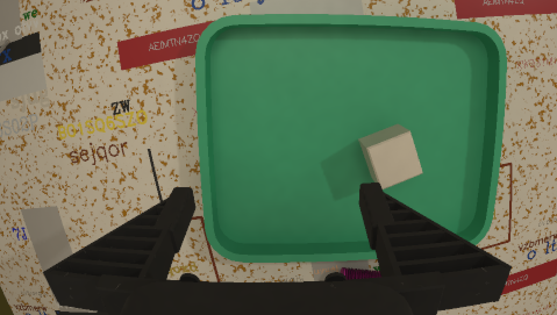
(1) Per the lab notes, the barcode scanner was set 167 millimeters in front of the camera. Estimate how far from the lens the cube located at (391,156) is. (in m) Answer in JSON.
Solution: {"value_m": 0.24}
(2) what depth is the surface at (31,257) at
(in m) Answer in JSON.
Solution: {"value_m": 0.307}
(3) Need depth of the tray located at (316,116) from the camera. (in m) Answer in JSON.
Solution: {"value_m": 0.266}
